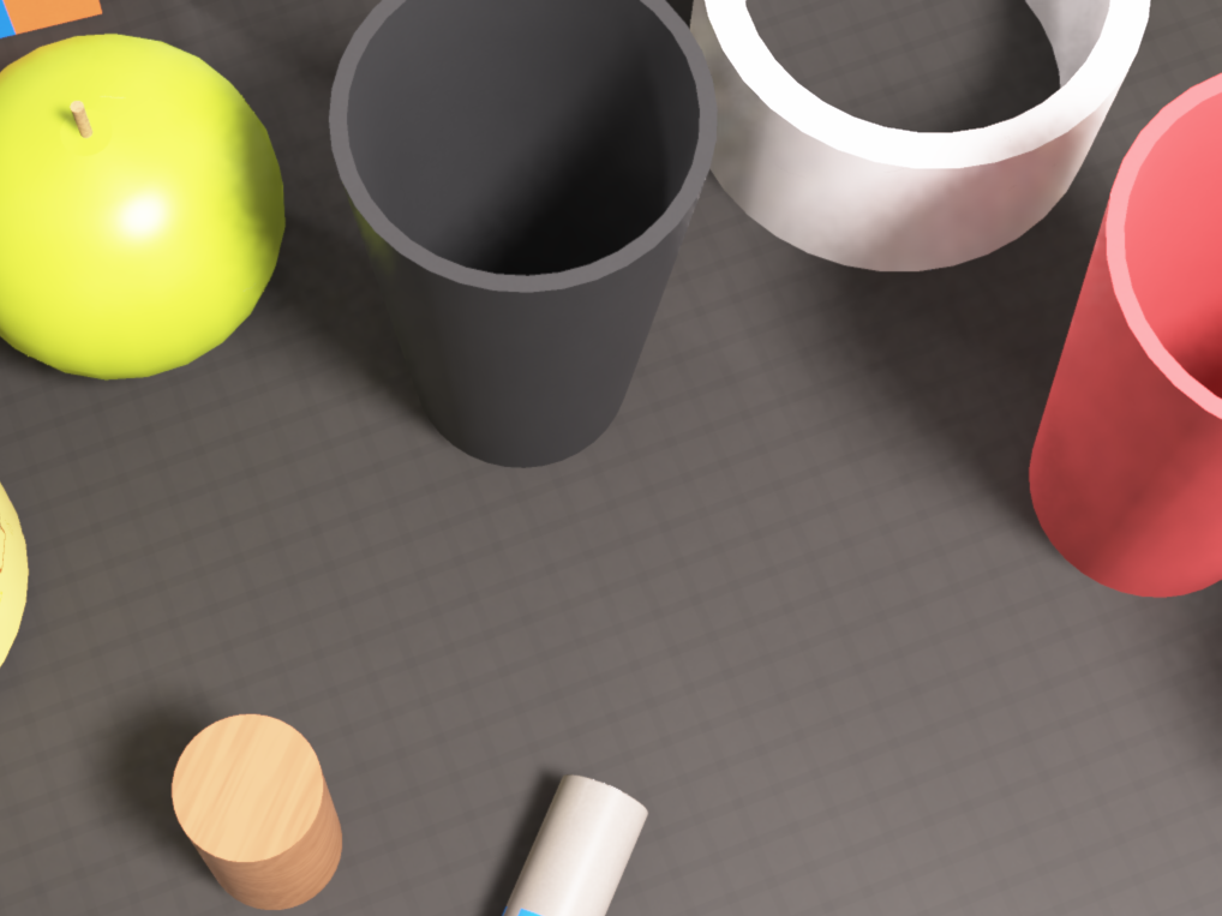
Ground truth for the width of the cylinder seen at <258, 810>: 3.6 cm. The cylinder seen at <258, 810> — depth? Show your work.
Actual size: about 3.6 cm (as stated)
Edge pixels: (198, 850), (322, 773)
Size in pixels = sqrt((322 - 198)^2 + (850 - 773)^2) = 146 px
Focal length: about 2370 px
Distance from the camera = focal length * actual size / size in pixels = 2370 * 3.6 / 146 = 58.4 cm
